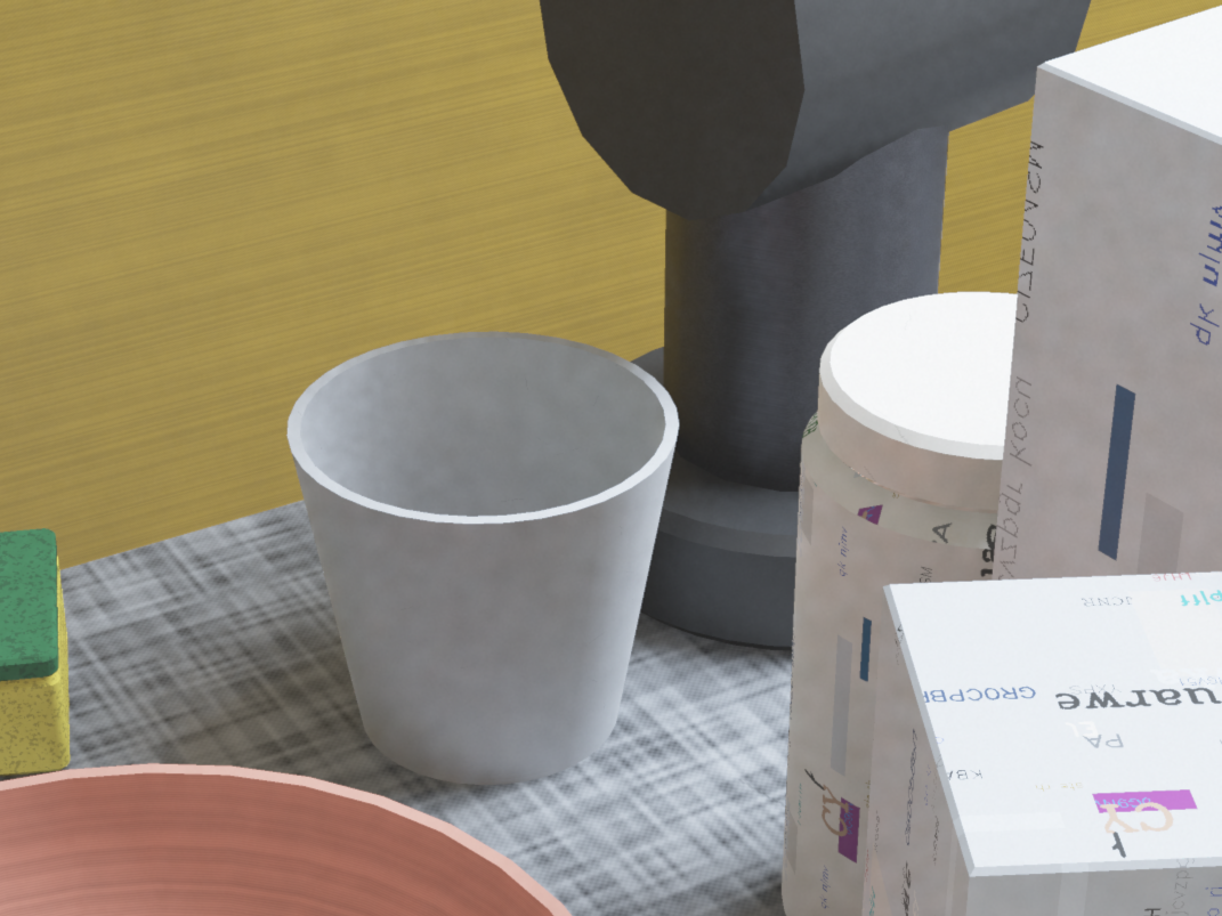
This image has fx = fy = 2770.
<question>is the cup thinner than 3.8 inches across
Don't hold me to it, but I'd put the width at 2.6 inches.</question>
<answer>Yes.</answer>
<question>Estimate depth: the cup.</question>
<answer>24.6 inches.</answer>
